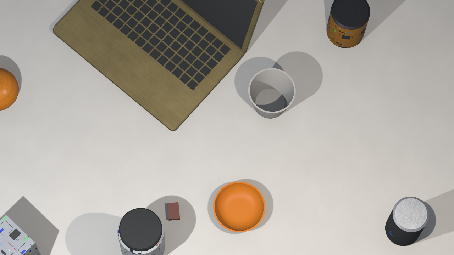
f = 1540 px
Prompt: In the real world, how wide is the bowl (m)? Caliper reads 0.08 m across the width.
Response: 0.08 m.

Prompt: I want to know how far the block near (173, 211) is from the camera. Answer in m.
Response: 2.38 m.

